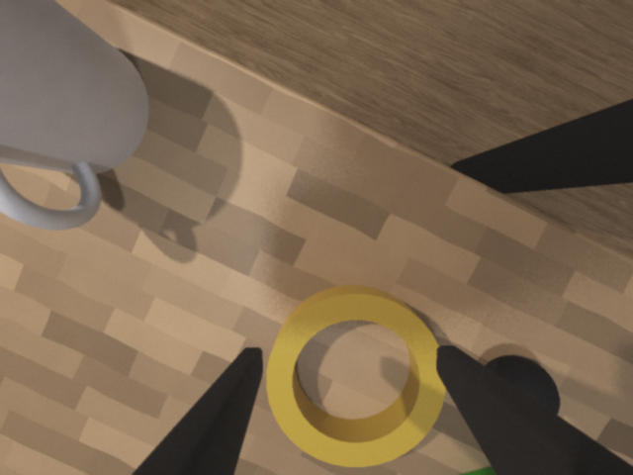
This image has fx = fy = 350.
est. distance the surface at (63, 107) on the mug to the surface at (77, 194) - 3.5 inches
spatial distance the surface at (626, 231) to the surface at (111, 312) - 42.7 inches
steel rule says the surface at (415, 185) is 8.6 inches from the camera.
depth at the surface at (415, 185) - 8.6 inches
